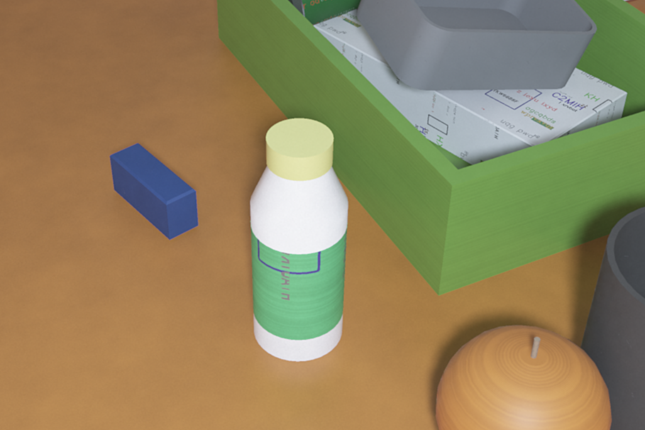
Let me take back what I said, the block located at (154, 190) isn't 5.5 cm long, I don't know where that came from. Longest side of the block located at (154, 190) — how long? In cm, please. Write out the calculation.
Depth ≈ 60.9 cm
Edge pixels: (114, 153), (195, 226)
Span in the image = √((195 − 114)² + (226 − 153)²) = 109 px
Focal length ≈ 1060 px
True span = depth × span in the image ÷ focal length = 60.9 × 109 ÷ 1060 = 6.3 cm
